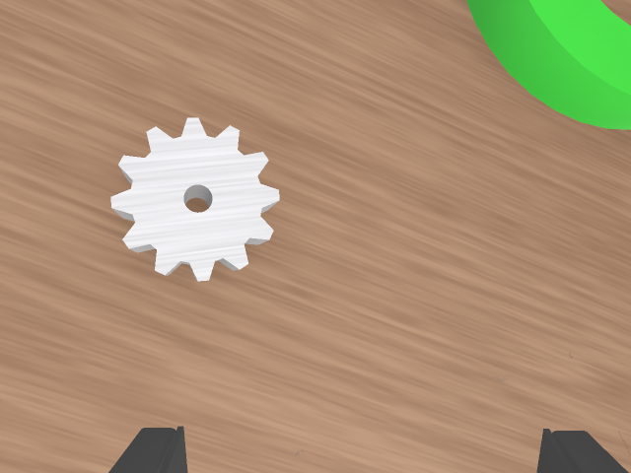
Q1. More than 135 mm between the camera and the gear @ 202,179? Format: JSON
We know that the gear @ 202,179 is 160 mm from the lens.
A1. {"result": true}

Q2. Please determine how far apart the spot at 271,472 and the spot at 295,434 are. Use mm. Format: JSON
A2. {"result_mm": 15}

